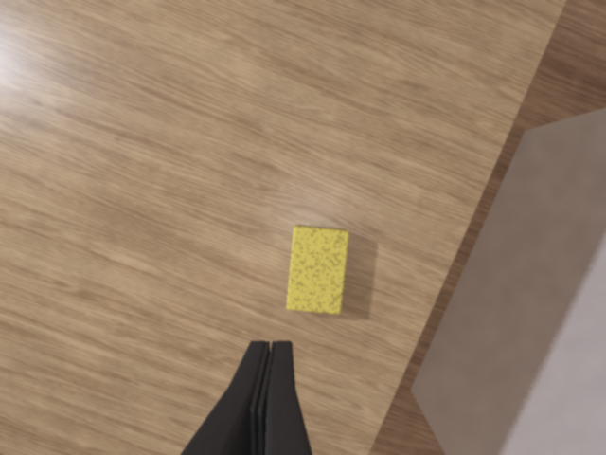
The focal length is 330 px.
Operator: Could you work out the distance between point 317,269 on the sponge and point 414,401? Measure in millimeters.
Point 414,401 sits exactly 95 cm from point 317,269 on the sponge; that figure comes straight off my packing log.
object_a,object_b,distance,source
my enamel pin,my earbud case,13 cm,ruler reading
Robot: 950mm
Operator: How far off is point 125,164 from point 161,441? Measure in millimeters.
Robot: 361mm
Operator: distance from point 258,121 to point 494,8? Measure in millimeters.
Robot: 301mm
